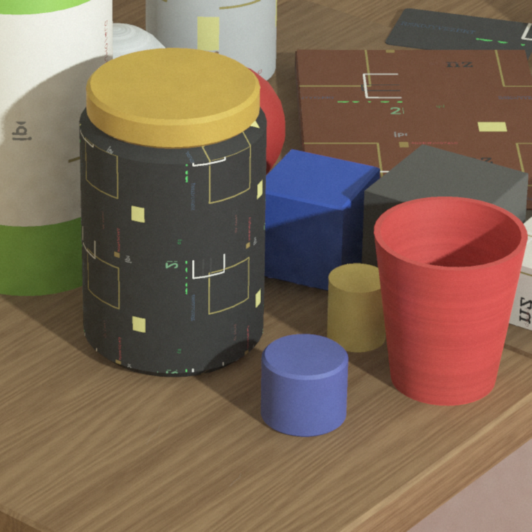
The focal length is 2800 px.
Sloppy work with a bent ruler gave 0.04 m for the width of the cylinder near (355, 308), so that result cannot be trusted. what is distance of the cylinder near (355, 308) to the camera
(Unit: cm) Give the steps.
Real span: about 2.7 cm
Edge pixels: (327, 307), (382, 307)
Apparent span = 382 - 327 = 55 px
Distance from the camera = focal length * real span / apparent span = 2800 * 2.7 / 55 = 137.5 cm
